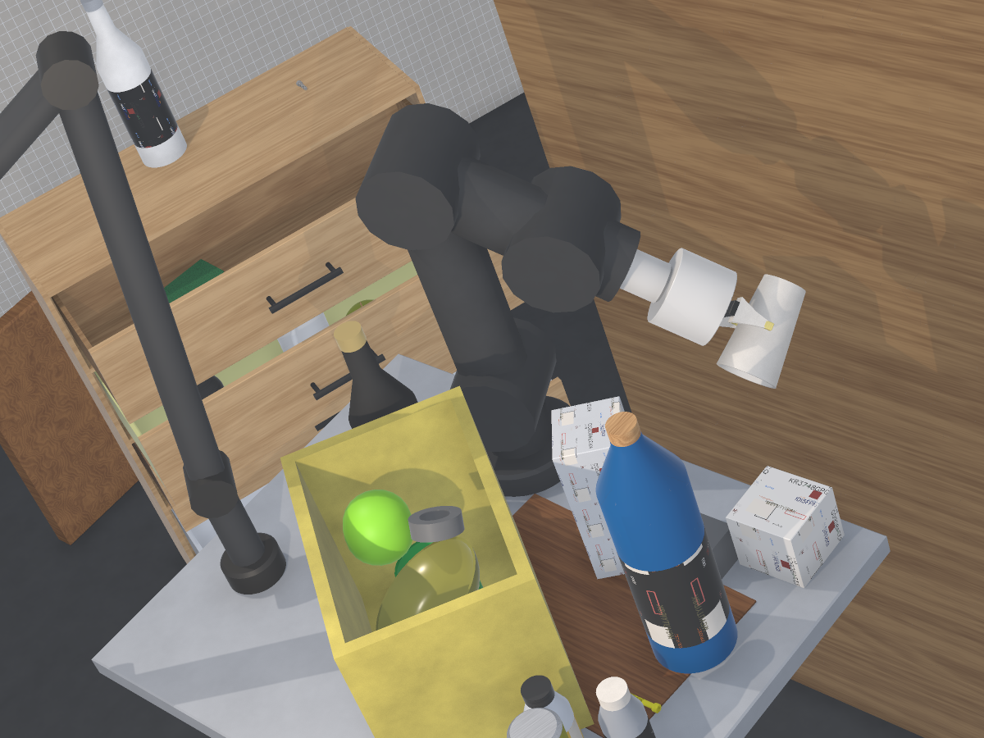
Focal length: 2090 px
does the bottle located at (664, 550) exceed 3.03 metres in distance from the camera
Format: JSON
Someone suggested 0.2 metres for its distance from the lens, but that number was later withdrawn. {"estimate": false}
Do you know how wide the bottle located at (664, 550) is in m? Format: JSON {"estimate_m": 0.09}
